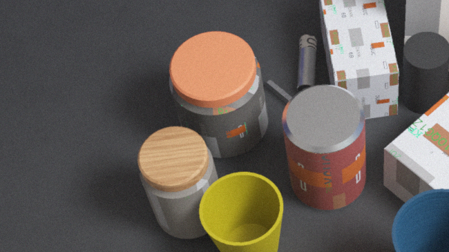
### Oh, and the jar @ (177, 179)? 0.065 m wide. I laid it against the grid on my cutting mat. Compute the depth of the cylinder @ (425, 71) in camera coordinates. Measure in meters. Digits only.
0.942

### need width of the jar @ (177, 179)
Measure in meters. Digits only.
0.065

